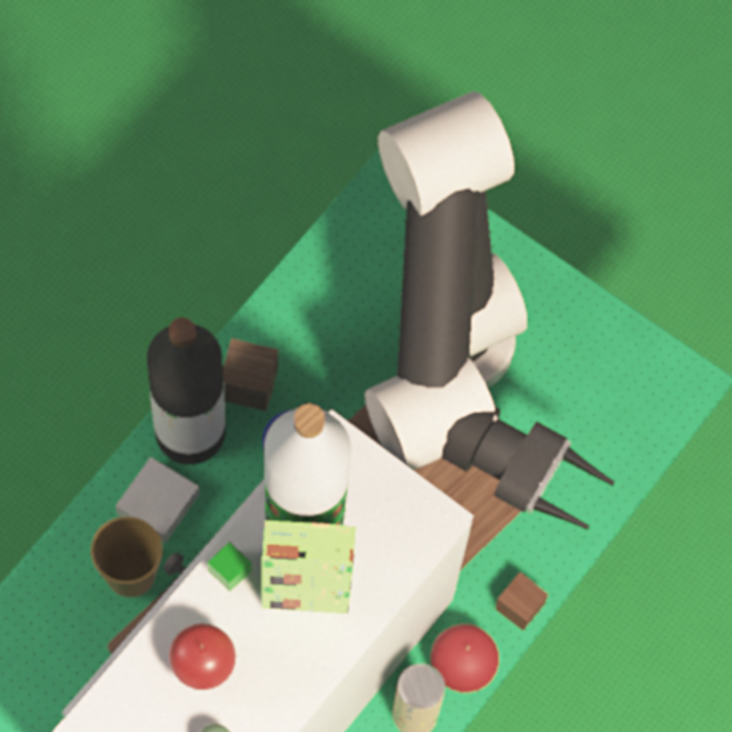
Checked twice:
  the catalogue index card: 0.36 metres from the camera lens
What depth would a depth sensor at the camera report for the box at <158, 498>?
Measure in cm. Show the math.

True size ≈ 7.3 cm
Edges: (133, 483), (182, 516)
Size in pixels = √((182 − 133)² + (516 − 483)²) = 59 px
Focal length ≈ 2350 px
Depth = focal length × true size ÷ size in pixels = 2350 × 7.3 ÷ 59 = 290.8 cm
